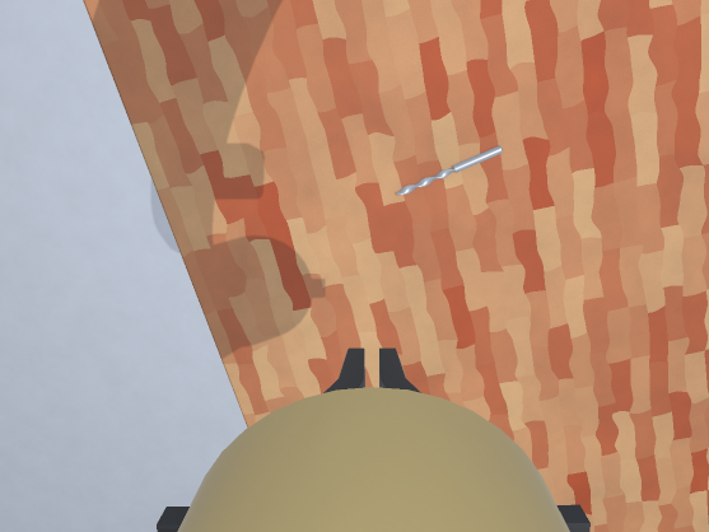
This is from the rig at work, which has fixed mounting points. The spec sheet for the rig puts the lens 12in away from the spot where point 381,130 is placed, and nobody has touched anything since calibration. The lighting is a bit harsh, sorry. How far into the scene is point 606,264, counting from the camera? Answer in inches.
13
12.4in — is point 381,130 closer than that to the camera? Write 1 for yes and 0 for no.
1
